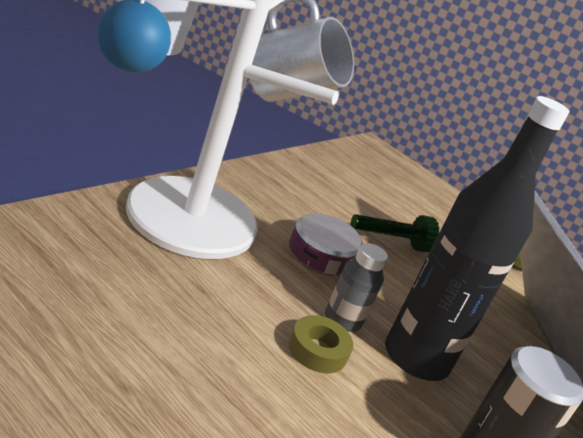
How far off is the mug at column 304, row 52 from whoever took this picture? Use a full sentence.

Seen from the camera, the mug at column 304, row 52 lies at a depth of 76.6cm.

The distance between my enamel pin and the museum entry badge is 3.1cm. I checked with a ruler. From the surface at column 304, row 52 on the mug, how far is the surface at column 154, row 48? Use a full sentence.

The vector from the surface at column 304, row 52 on the mug to the surface at column 154, row 48 has a length of 25.2cm.

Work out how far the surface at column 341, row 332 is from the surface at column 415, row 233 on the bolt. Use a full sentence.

Between the surface at column 415, row 233 on the bolt and the surface at column 341, row 332, the distance is 25.8cm.

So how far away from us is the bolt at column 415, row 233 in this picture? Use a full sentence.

In camera coordinates, the bolt at column 415, row 233 has a depth of 93.1cm.

